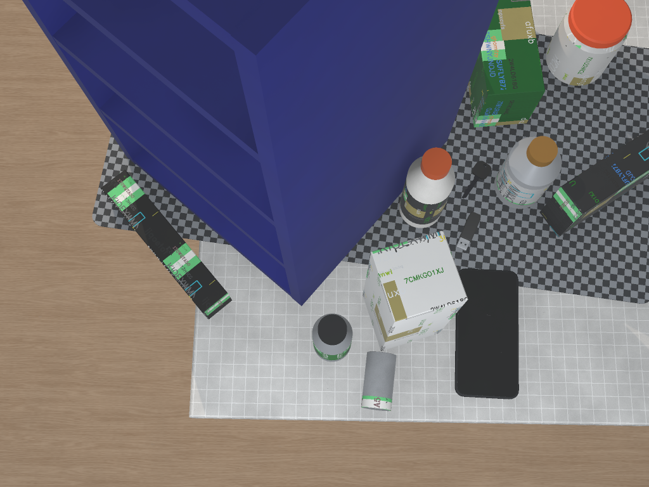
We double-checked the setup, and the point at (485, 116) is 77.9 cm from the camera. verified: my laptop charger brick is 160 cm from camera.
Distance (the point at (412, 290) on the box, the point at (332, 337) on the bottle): 10.3 cm
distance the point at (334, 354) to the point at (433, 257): 14.3 cm
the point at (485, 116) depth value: 77.9 cm
